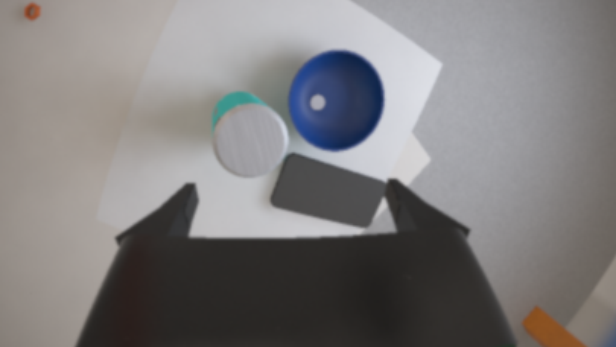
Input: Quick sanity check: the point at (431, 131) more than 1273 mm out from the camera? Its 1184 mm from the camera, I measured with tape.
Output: no
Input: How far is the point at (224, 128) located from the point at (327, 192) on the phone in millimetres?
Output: 191 mm
